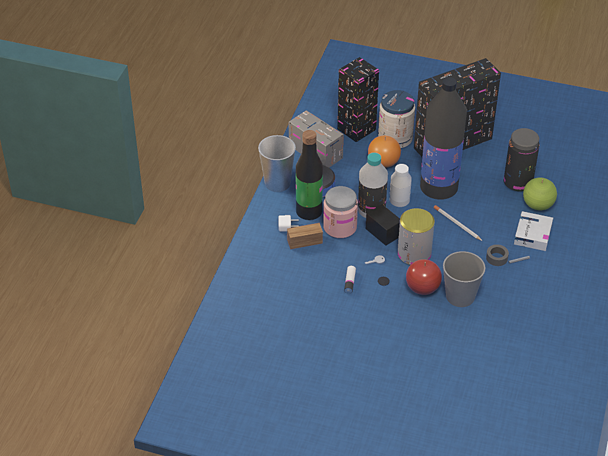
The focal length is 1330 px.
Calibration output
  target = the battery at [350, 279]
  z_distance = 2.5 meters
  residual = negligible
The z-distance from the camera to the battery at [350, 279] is 2.5 meters.
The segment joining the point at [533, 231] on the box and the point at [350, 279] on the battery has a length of 0.4 meters.
